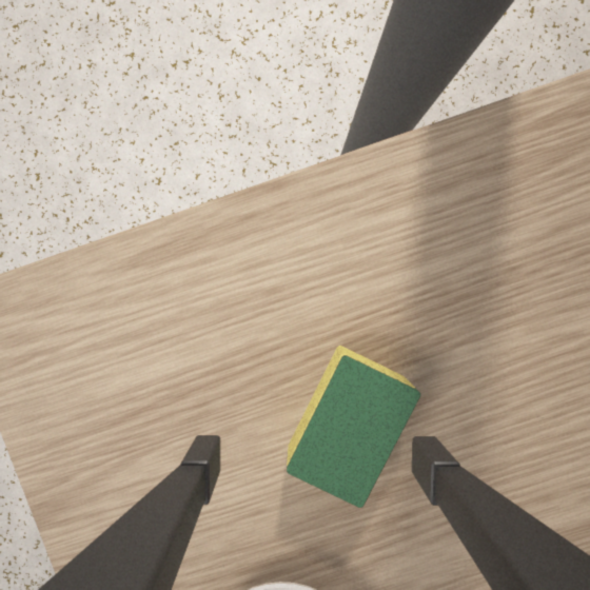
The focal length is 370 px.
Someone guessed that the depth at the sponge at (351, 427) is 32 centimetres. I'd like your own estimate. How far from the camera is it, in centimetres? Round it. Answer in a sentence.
I'd say 24 centimetres.
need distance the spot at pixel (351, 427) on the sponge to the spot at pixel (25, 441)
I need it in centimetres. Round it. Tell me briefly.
Somewhere around 25 centimetres.
